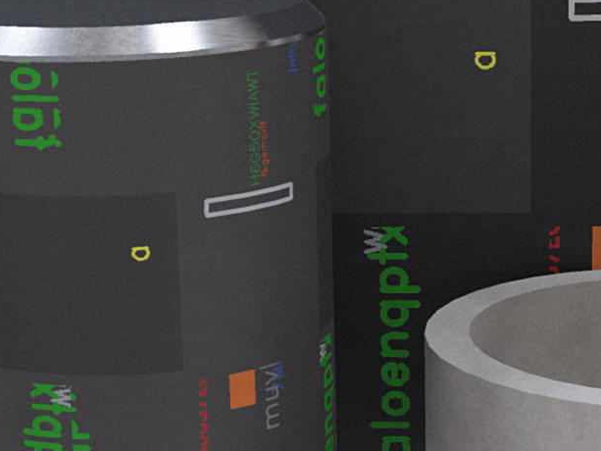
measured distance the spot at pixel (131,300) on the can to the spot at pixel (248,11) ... 5.3 cm
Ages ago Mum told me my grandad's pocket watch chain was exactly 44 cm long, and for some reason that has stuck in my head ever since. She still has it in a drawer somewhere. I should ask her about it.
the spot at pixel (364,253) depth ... 40.6 cm
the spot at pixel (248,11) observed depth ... 32.8 cm
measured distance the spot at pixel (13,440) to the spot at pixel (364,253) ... 10.3 cm
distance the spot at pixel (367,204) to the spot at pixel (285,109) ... 7.9 cm
